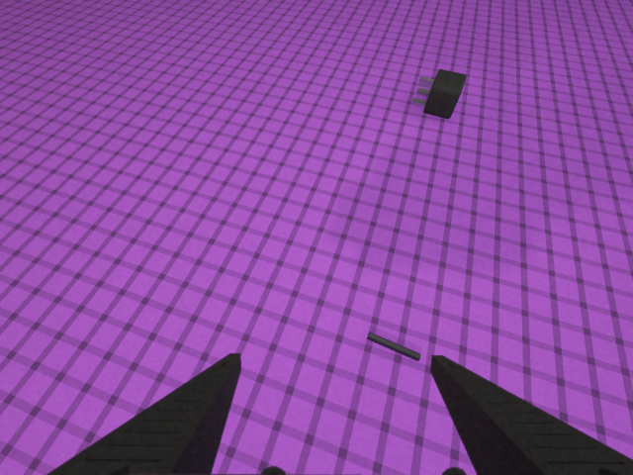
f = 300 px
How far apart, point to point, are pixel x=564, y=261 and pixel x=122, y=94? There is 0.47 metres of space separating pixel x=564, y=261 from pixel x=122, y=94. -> 0.47 metres
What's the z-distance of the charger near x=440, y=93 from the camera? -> ~0.305 metres
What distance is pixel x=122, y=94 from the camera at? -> ~0.349 metres
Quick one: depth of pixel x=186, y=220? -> ~0.254 metres
